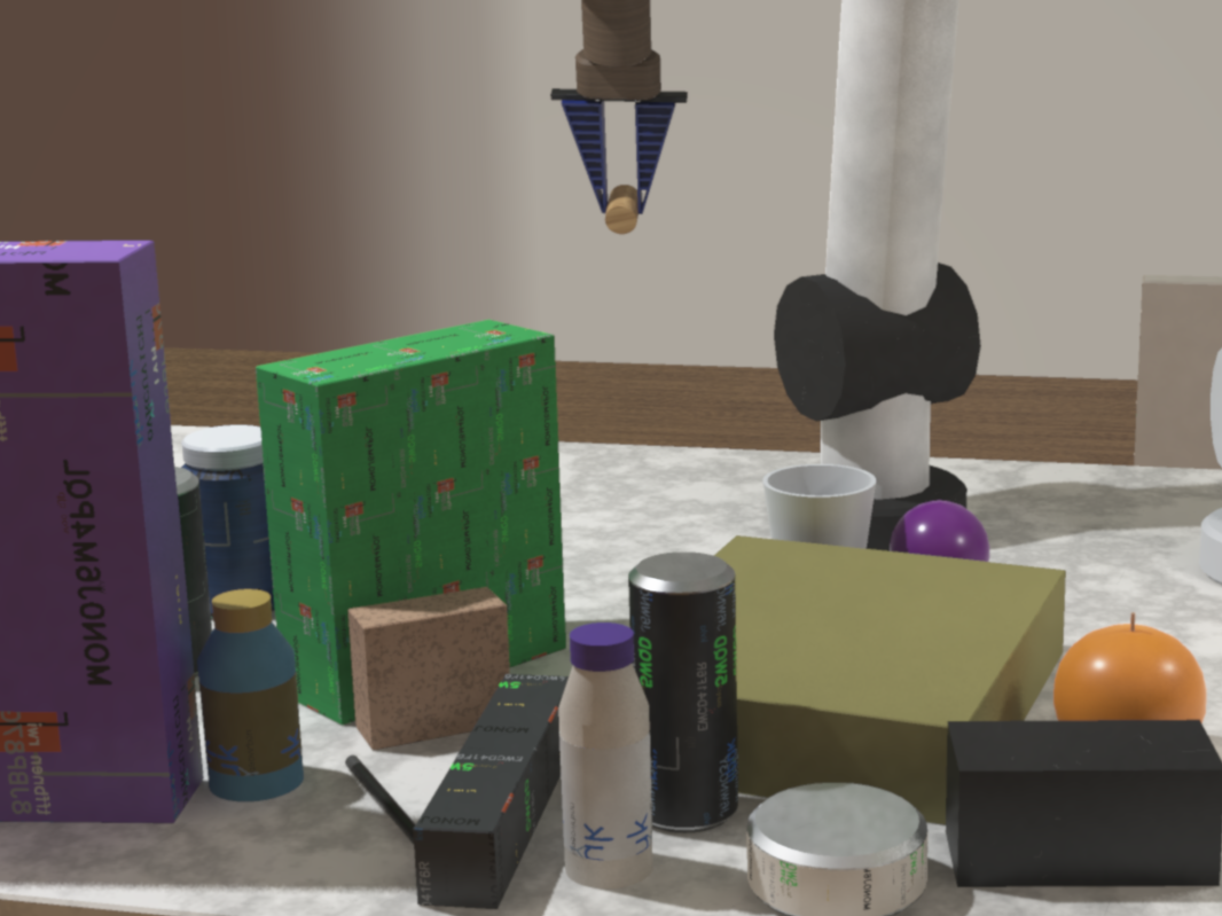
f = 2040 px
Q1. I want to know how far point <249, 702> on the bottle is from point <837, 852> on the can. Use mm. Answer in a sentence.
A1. The direct distance between point <249, 702> on the bottle and point <837, 852> on the can works out to 325 mm.

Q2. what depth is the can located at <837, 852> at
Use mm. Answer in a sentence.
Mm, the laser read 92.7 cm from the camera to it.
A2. Measured from the camera, the can located at <837, 852> is 927 mm away.

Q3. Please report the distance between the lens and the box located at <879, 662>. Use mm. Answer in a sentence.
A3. In camera coordinates, the box located at <879, 662> has a depth of 1094 mm.

